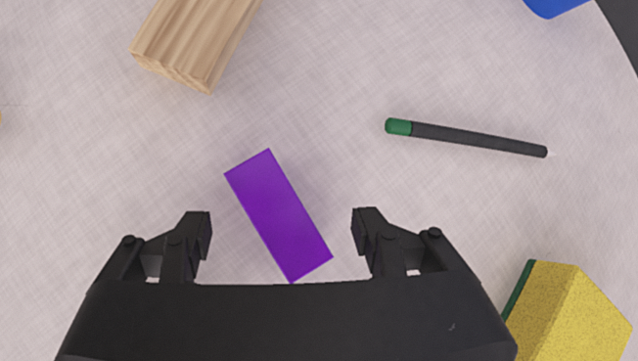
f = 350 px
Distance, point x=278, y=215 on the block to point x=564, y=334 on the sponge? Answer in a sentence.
The vector from point x=278, y=215 on the block to point x=564, y=334 on the sponge has a length of 0.154 meters.
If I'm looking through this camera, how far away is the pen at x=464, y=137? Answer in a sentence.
The pen at x=464, y=137 has a depth from the camera of 0.163 meters.
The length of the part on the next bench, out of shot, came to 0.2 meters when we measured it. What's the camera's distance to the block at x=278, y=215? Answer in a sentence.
The camera is separated from the block at x=278, y=215 by 0.125 meters.
